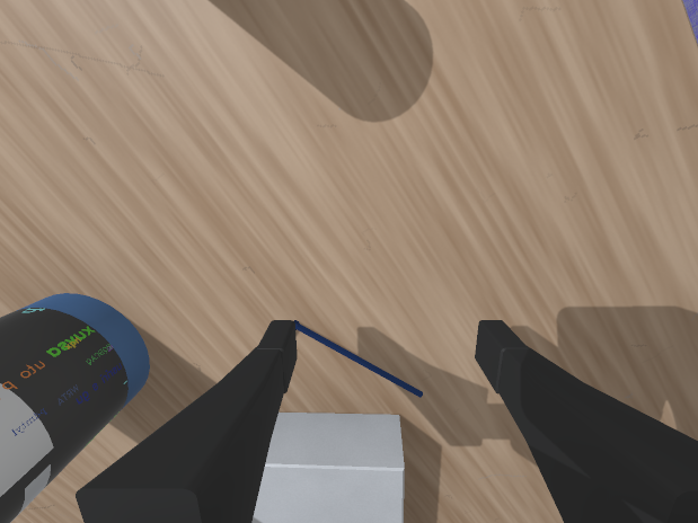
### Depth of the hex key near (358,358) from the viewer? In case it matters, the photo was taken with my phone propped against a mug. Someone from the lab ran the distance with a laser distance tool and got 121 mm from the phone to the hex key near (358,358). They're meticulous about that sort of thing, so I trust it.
The stated value is 121 mm.

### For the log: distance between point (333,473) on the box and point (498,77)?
134 mm

